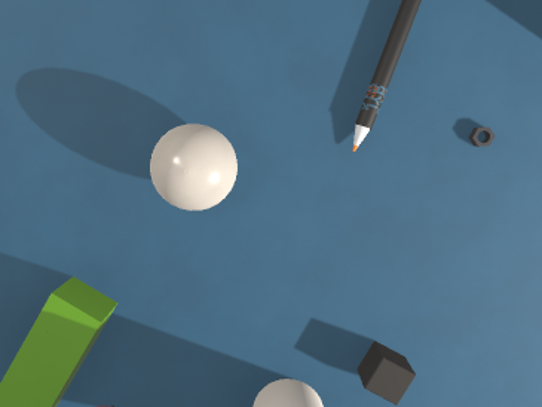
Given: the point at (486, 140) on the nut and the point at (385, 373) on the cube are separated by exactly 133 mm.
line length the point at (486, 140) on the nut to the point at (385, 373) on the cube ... 133 mm
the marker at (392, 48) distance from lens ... 222 mm
